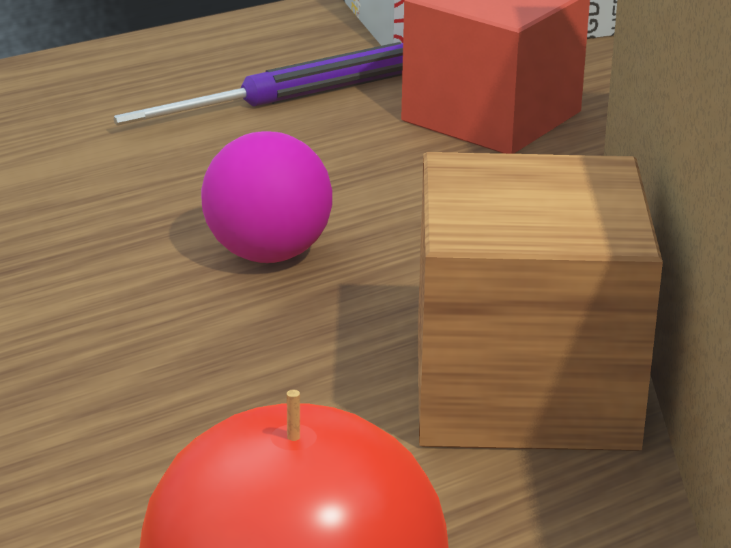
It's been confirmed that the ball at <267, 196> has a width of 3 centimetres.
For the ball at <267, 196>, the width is 3 centimetres.
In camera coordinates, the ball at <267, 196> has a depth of 41 centimetres.
